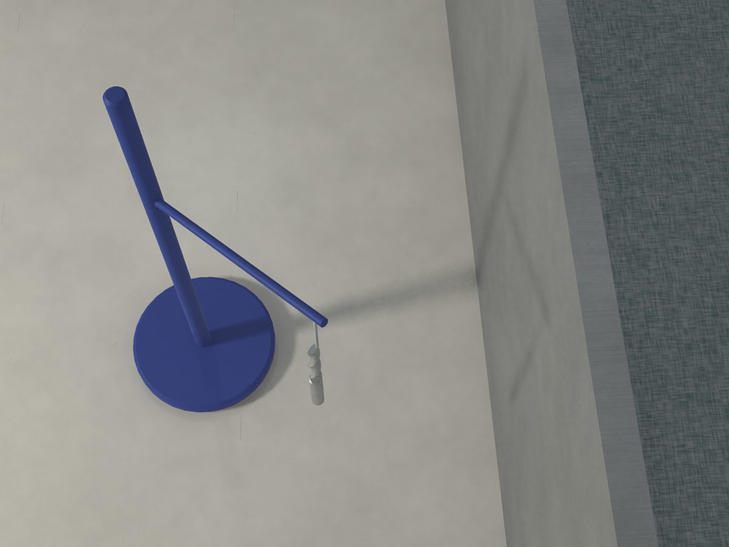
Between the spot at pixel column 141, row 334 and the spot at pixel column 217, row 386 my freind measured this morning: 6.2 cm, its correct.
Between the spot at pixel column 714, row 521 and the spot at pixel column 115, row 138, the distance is 76 cm.
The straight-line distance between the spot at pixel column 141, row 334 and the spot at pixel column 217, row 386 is 6.2 cm.
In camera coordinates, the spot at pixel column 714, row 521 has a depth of 116 cm.
